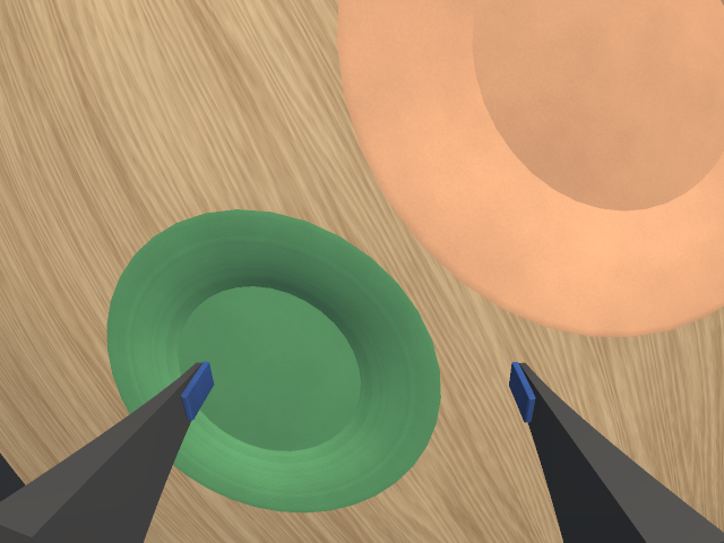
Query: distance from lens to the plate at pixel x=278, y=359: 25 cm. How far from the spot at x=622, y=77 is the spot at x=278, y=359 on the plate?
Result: Straight line: 23.6 cm.
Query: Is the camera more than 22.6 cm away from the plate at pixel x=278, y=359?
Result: Yes.
